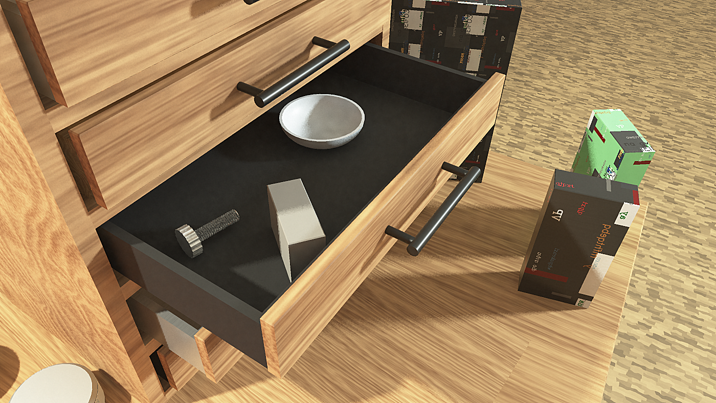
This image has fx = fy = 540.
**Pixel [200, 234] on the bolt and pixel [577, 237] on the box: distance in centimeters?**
41.3 centimetres.

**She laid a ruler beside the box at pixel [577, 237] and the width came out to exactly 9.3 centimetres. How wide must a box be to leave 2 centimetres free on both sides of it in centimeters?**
13.3 centimetres.

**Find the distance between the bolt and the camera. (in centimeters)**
47.1 centimetres.

